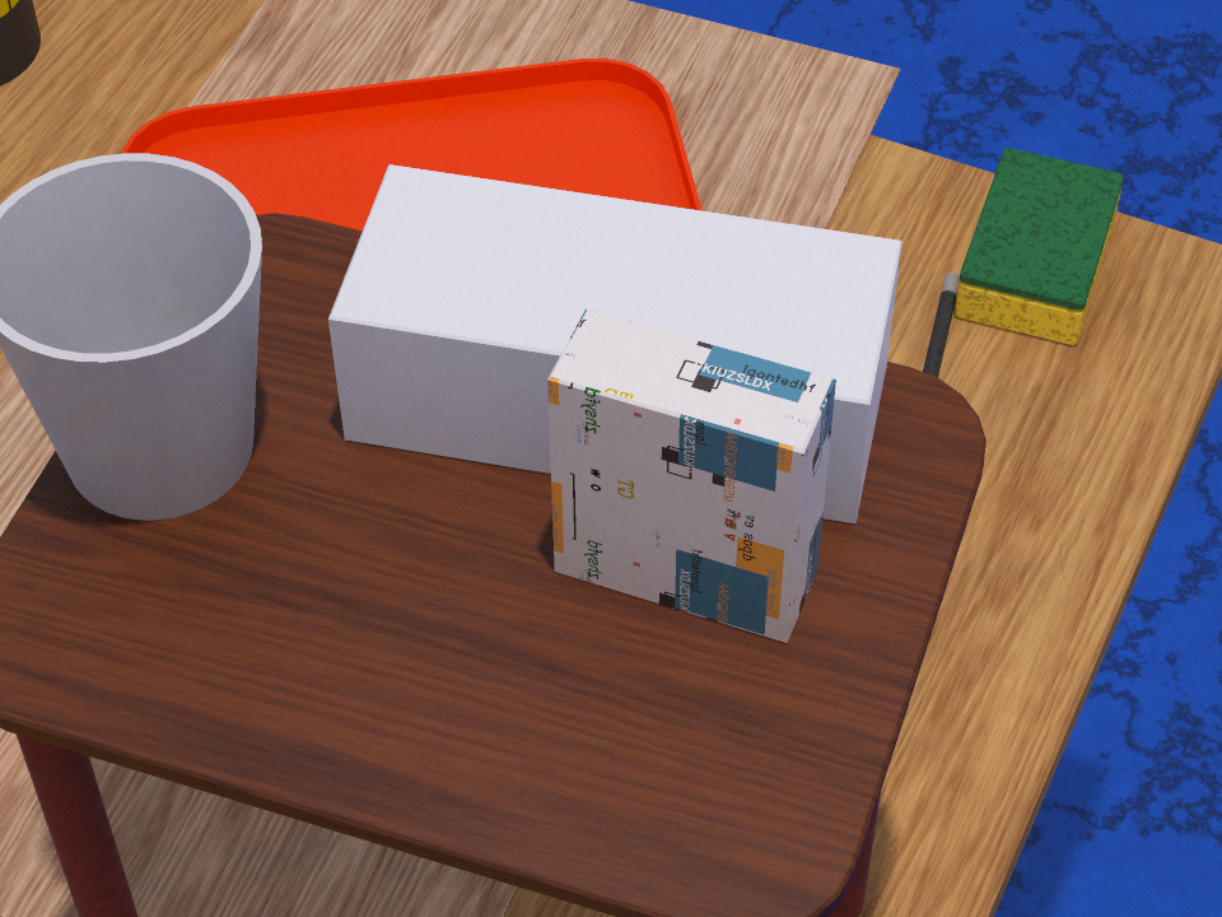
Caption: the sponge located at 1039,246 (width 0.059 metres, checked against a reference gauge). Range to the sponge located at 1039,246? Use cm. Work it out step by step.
Real size = 5.9 cm (your figure)
Edges: (976, 226), (1099, 263)
Size in pixels = √((1099 - 976)² + (263 - 226)²) = 128 px
Focal length ≈ 2470 px
Distance from the camera = focal length × real size / size in pixels = 2470 × 5.9 / 128 = 113.9 cm
